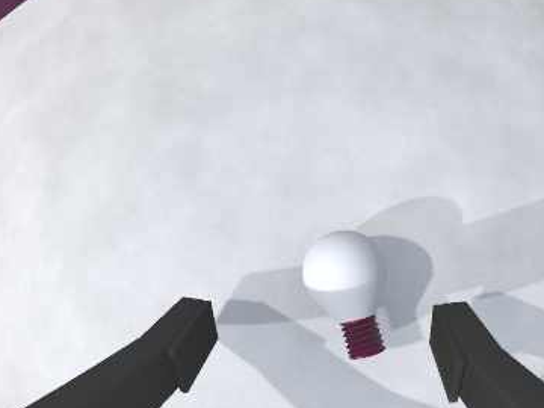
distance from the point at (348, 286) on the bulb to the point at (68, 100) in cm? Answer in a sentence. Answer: That's roughly 16 centimeters.
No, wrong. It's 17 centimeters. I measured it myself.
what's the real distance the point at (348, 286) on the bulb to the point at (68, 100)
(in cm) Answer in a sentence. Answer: It comes to 17 centimeters.
